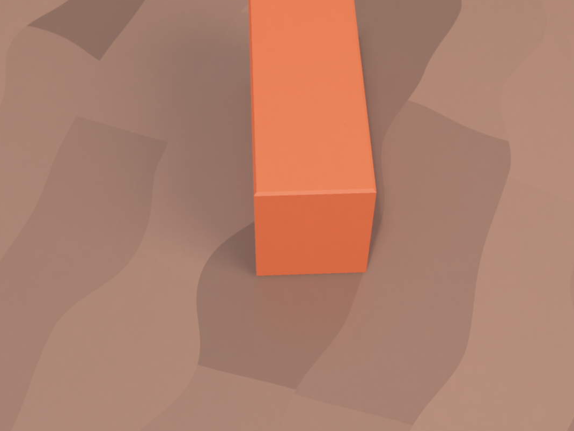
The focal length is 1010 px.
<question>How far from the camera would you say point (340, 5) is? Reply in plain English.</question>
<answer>It's roughly 12.6 in from the lens.</answer>
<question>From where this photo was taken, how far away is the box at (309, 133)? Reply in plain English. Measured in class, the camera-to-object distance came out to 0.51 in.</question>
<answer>Roughly 11.4 in. The 0.51 in figure must have the wrong number or unit.</answer>
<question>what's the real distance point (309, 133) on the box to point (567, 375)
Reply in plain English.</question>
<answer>Around 4 in, point to point.</answer>
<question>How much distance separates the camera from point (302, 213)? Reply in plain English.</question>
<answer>Depth: 11.2 in.</answer>
